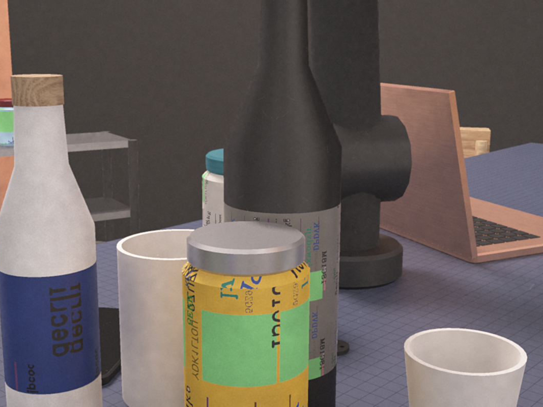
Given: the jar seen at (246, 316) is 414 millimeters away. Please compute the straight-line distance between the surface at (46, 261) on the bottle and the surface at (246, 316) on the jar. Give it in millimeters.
131 millimeters
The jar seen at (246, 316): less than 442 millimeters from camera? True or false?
true
